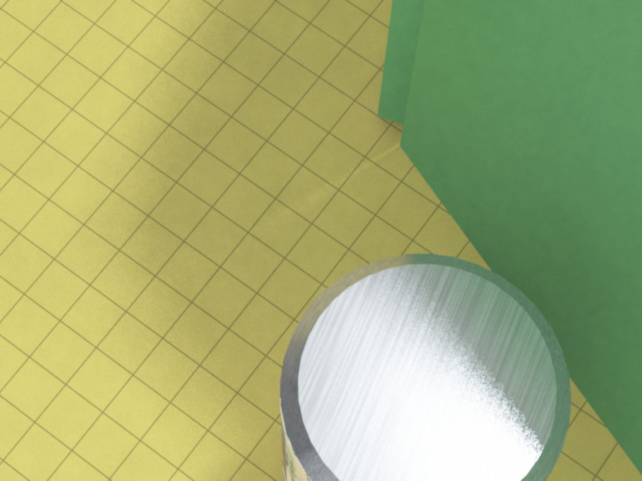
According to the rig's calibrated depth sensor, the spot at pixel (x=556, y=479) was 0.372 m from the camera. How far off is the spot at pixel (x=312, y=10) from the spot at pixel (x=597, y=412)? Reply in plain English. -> 0.149 m
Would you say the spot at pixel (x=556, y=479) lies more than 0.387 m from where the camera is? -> No
